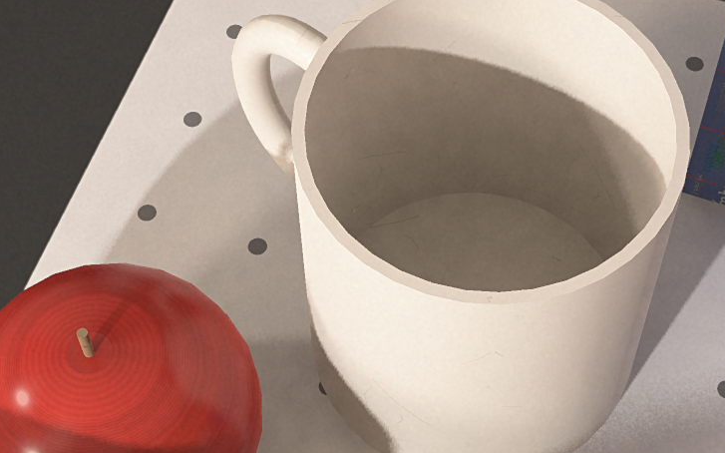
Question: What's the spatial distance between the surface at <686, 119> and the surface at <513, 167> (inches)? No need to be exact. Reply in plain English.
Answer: It comes to 4 inches.

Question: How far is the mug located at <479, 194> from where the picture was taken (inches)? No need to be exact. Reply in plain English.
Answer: The mug located at <479, 194> sits about 19 inches away.

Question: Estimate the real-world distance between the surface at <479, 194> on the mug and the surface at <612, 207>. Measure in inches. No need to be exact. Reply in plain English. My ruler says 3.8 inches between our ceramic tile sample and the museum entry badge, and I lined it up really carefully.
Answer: Around 2 inches.

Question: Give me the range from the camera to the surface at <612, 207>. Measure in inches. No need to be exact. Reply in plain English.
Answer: It's 18 inches away.

